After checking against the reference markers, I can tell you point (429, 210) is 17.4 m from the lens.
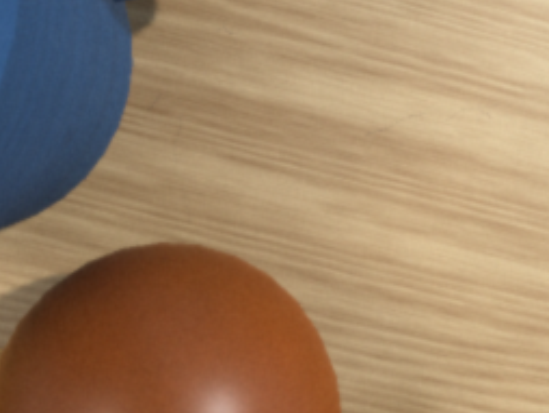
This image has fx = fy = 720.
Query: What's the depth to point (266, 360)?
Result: About 11.7 cm.
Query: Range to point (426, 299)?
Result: About 17.5 cm.
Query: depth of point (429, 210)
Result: That 17.4 m doesn't fit this picture. I'd estimate 17.4 cm.
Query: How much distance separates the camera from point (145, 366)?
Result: About 11 cm.
